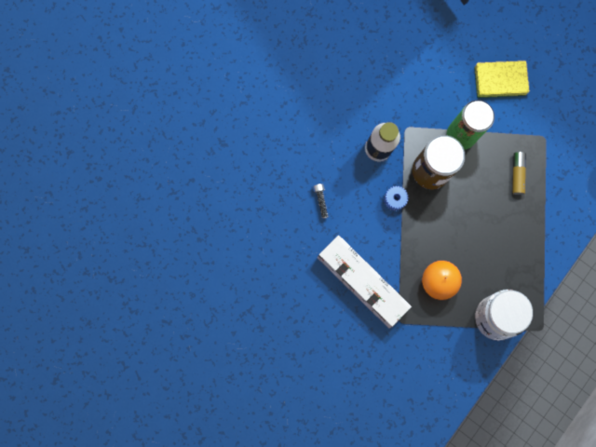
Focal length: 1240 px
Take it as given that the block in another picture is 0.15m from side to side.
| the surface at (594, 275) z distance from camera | 2.98m. |
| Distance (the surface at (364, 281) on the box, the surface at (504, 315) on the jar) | 0.23m. |
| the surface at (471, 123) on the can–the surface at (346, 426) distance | 0.53m. |
